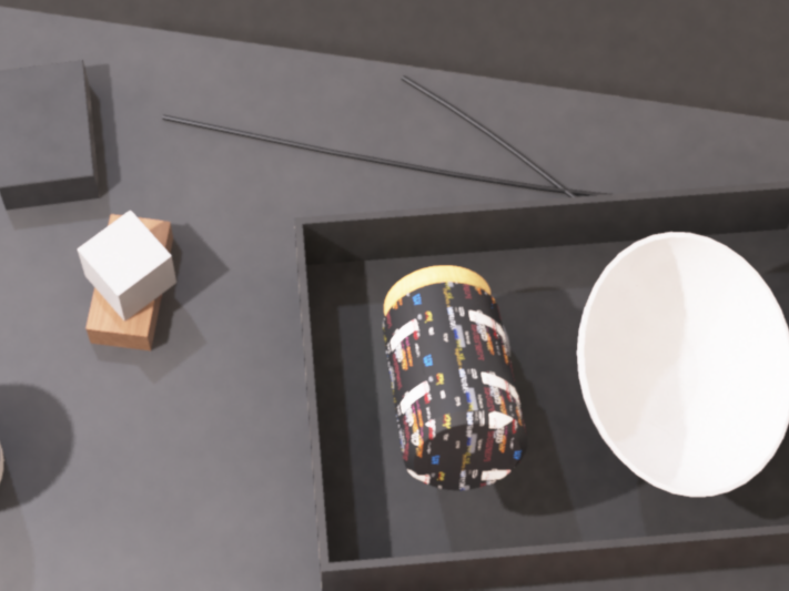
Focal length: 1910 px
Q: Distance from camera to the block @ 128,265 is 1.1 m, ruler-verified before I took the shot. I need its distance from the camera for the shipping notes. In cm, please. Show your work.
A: Distance from the camera: about 110.0 cm (from the question)
There's nothing to calculate: the depth is 110.0 cm.
